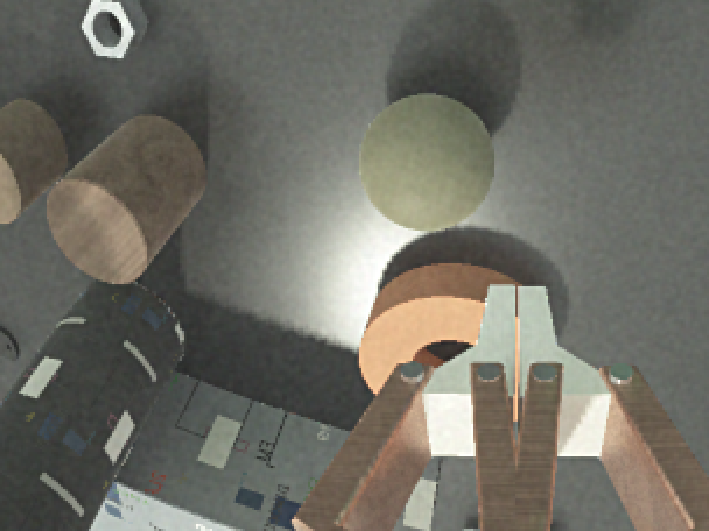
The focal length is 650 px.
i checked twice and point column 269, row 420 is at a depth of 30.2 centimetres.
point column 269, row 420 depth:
30.2 centimetres
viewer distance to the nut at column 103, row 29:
20.6 centimetres
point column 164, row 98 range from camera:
22.1 centimetres
